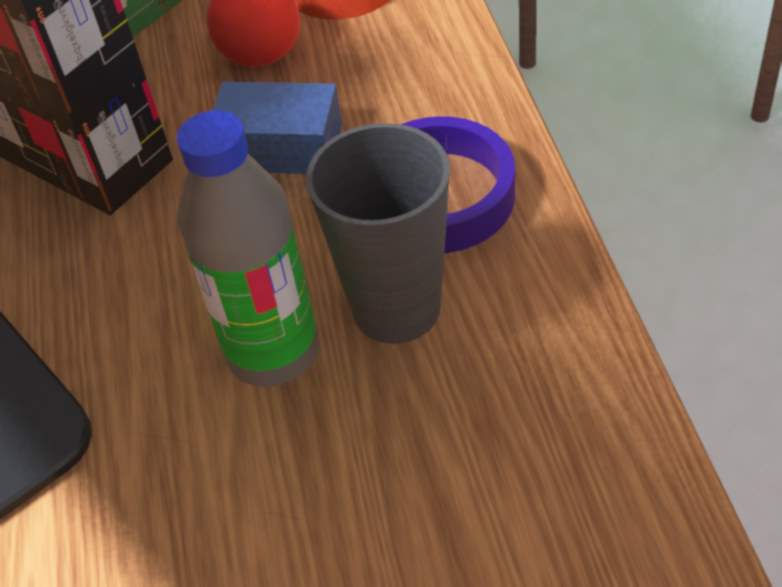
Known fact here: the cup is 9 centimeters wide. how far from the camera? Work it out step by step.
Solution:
True size = 9.0 cm (your figure)
Edge pixels: (331, 252), (446, 211)
Size in pixels = sqrt((446 - 331)^2 + (252 - 211)^2) = 122 px
Focal length ≈ 1110 px
Depth = focal length * true size / size in pixels = 1110 * 9.0 / 122 = 81.9 cm
